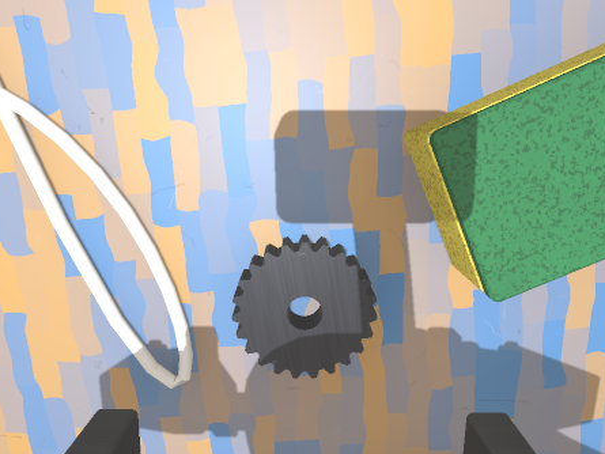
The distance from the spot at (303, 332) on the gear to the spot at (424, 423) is 75 millimeters.
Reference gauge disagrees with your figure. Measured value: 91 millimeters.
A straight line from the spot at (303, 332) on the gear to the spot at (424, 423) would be 91 millimeters long.
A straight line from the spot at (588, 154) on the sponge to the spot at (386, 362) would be 132 millimeters long.
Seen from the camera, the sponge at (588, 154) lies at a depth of 159 millimeters.
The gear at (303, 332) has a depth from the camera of 206 millimeters.
